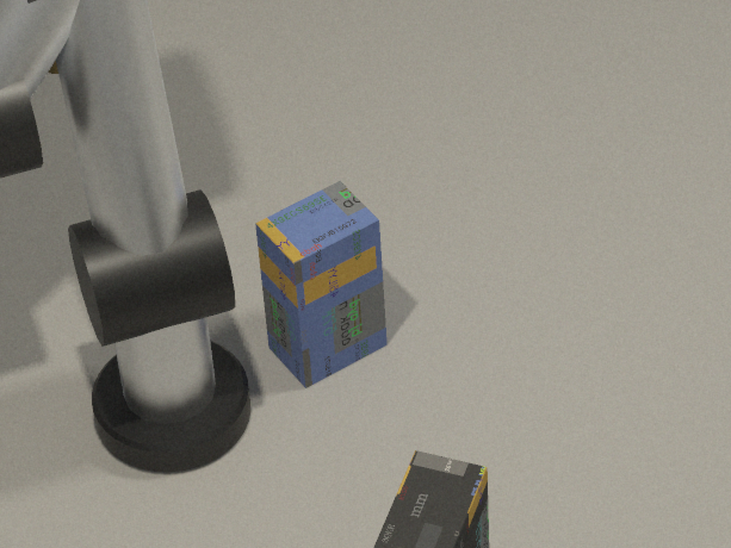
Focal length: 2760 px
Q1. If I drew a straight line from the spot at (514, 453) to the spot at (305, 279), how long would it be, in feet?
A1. Roughly 0.8 feet.

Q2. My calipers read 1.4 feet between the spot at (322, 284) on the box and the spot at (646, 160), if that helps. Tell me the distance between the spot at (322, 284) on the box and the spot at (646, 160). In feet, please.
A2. 1.4 feet.

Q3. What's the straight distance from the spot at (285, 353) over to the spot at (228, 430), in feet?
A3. Roughly 0.4 feet.

